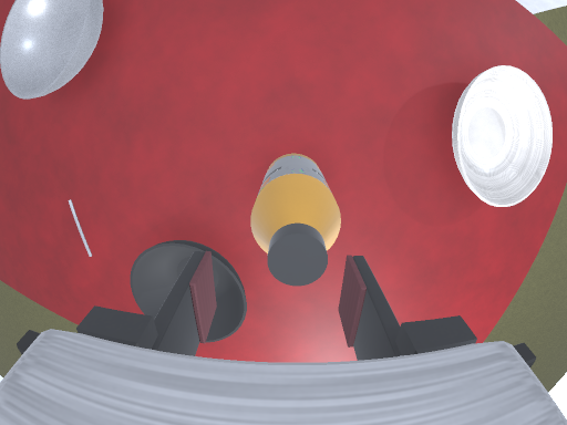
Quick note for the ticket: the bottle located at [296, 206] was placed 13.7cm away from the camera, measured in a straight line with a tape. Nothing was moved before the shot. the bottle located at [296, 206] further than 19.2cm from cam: no
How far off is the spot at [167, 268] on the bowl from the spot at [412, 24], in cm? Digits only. 34.6
